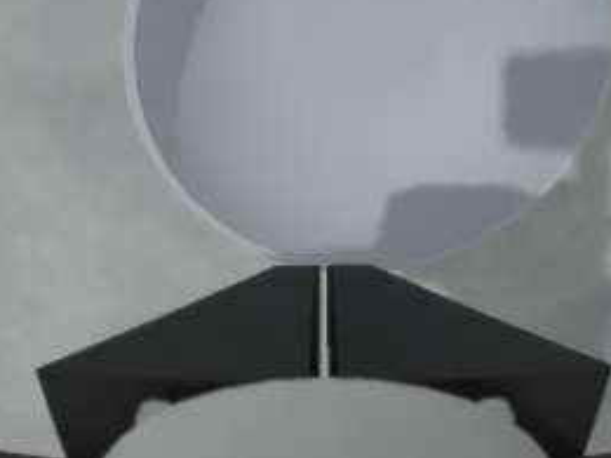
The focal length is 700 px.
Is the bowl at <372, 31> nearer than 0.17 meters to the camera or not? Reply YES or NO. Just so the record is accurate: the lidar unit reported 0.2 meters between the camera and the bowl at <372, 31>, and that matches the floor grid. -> NO.
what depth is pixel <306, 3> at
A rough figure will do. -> 0.19 meters.
